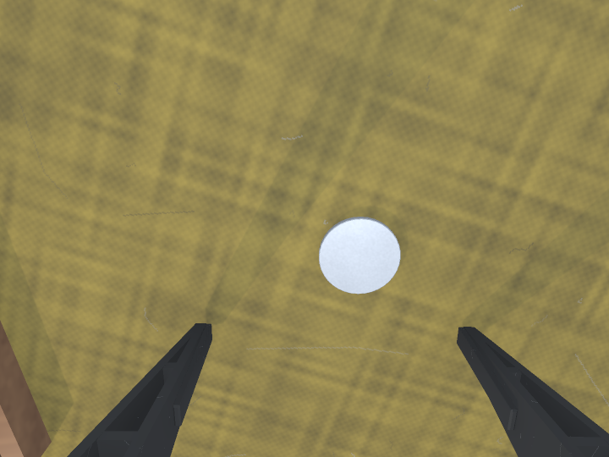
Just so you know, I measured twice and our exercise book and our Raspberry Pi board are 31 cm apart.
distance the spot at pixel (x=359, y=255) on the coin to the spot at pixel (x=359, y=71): 5 cm.
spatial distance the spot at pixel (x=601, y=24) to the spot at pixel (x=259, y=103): 8 cm.
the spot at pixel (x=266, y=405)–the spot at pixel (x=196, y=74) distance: 10 cm.
